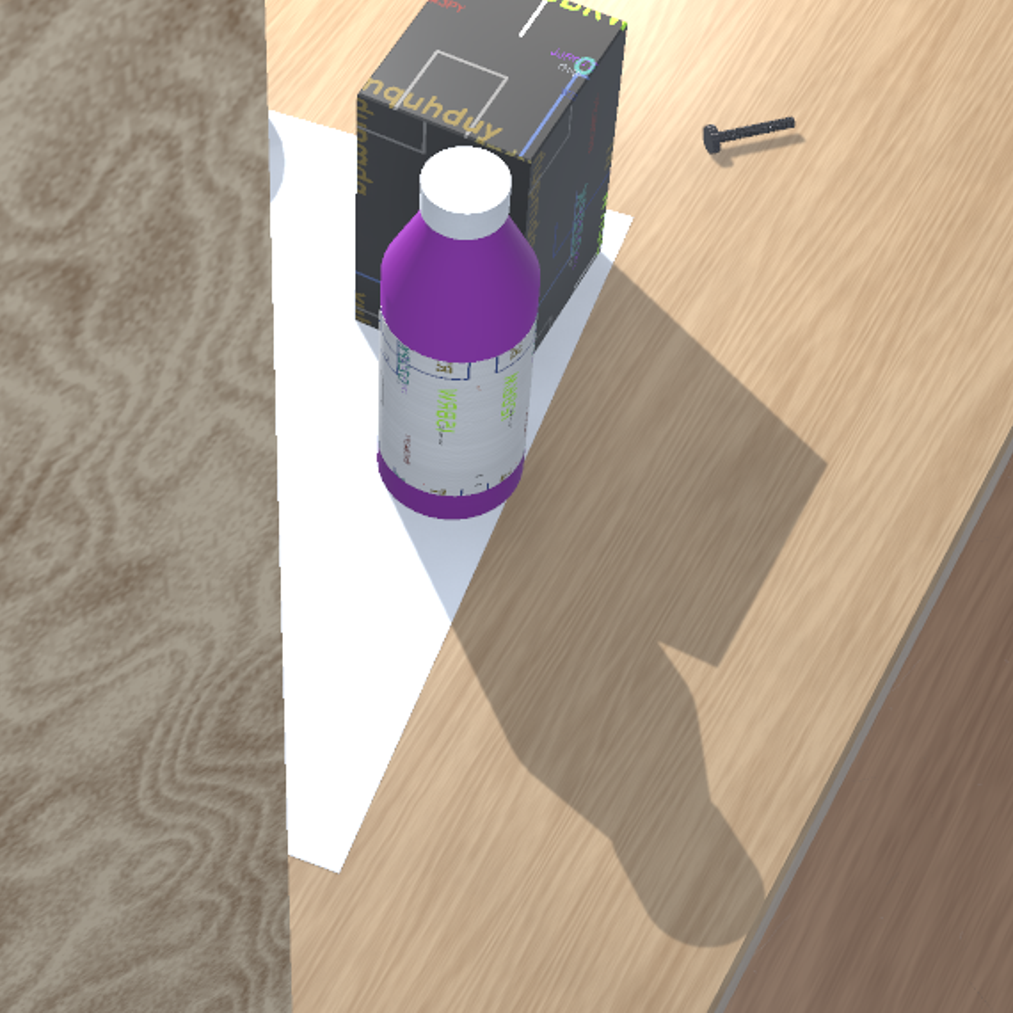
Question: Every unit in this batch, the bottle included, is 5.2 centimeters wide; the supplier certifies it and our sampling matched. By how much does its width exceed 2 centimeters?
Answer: 3.2 centimeters

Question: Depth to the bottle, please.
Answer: 91.7 centimeters

